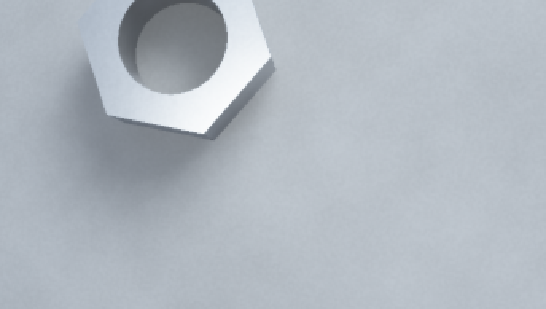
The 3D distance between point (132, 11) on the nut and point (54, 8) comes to 2.8 cm.
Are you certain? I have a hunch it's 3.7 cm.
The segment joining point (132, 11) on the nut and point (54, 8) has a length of 2.8 cm.
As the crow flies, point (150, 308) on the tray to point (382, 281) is 5.5 cm.
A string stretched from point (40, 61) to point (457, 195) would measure 10.5 cm.
